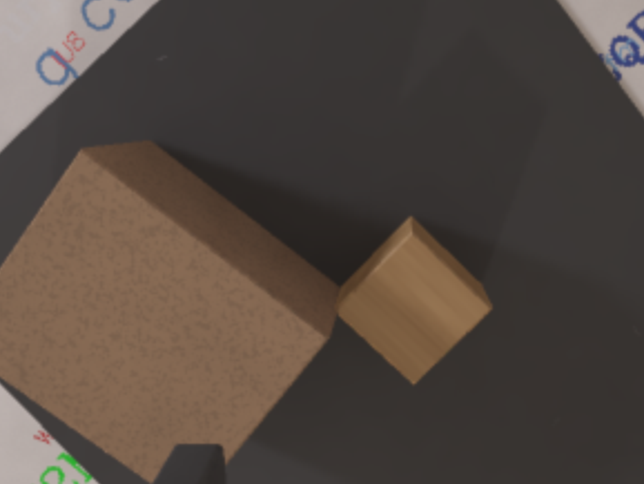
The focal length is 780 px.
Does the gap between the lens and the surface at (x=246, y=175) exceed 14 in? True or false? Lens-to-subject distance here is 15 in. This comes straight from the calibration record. true
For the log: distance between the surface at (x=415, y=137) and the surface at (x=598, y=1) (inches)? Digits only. 4
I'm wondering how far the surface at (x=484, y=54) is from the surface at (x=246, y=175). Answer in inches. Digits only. 5
